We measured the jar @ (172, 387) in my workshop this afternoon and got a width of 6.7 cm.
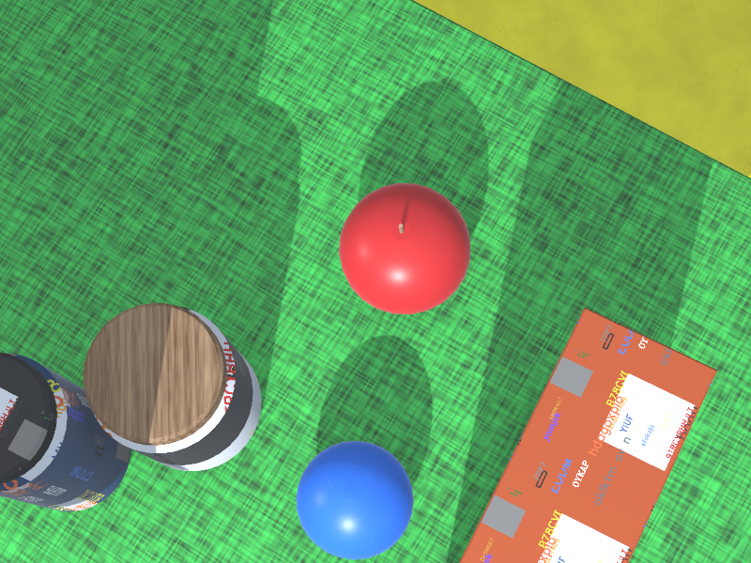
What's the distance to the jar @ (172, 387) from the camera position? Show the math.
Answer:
Real size = 6.7 cm (from the question)
Opposite edges: (118, 441), (224, 336)
Size in pixels = √((224 − 118)² + (441 − 336)²) = 149 px
Focal length ≈ 1250 px
Depth = focal length × real size / size in pixels = 1250 × 6.7 / 149 = 56.2 cm
